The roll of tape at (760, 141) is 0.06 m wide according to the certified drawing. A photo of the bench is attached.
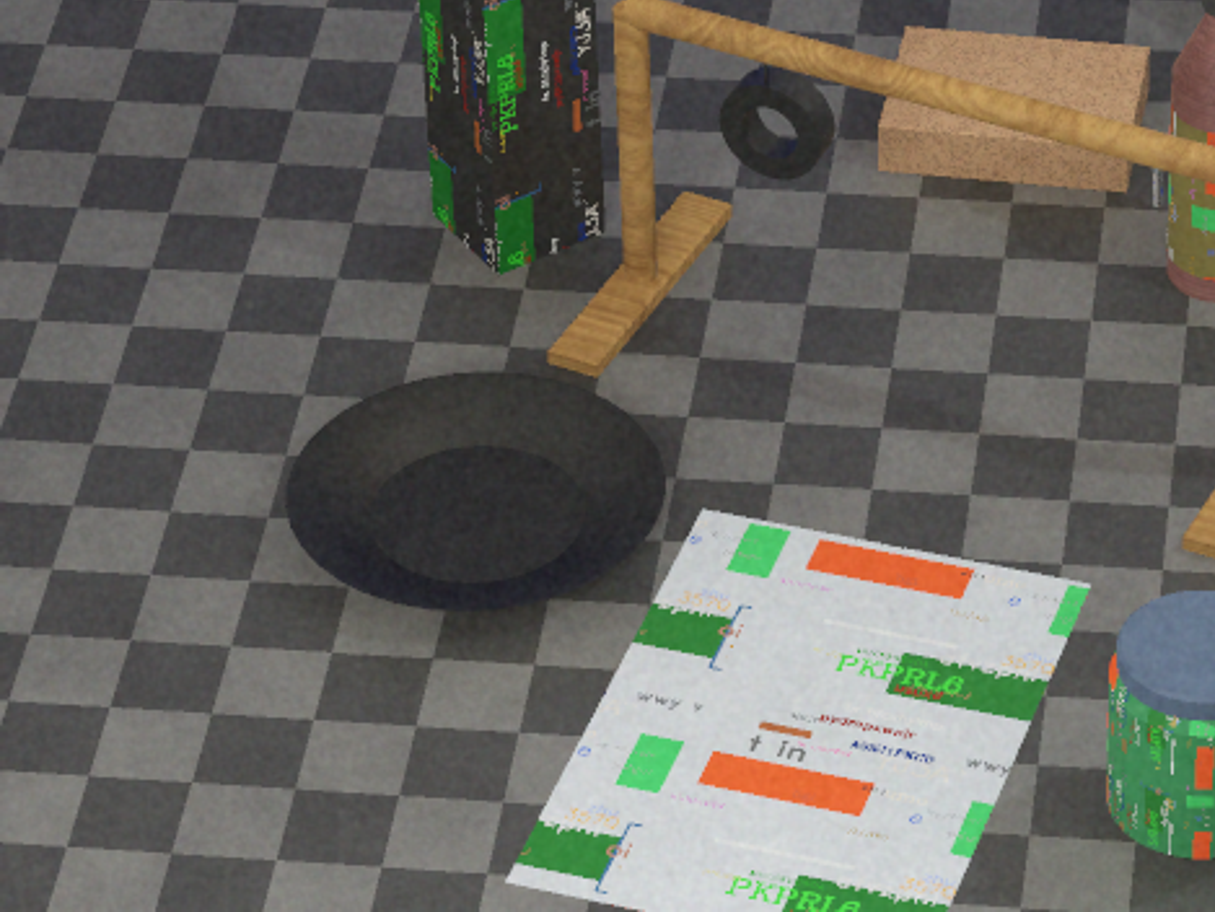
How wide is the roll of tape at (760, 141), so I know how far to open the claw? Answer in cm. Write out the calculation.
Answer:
Real size ≈ 6.0 cm, as given
So the width is 6.0 cm.
